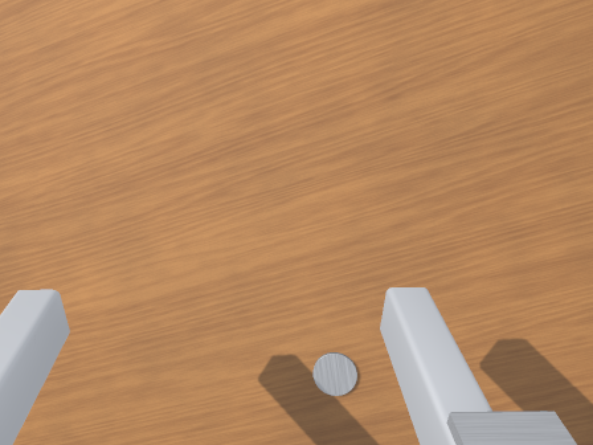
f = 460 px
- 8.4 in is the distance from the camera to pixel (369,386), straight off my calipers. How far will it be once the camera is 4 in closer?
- 4.4 in.
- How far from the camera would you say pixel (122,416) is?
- 9 in.
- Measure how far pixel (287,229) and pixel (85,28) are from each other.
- 5.4 in.
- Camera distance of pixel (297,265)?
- 8.4 in.
